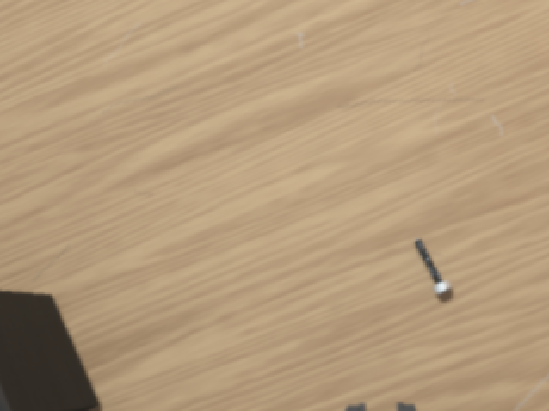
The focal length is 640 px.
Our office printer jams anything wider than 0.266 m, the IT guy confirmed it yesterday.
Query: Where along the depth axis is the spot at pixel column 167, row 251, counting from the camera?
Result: Around 0.24 m.
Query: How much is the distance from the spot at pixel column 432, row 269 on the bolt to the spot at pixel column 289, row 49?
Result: 0.098 m or so.
